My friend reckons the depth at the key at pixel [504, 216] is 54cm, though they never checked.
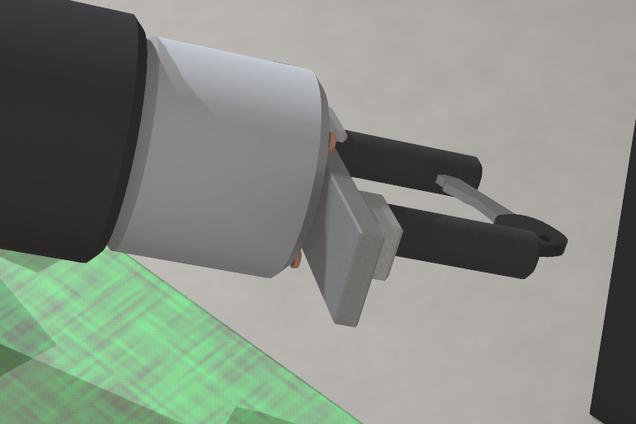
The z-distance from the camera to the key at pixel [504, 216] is 42cm.
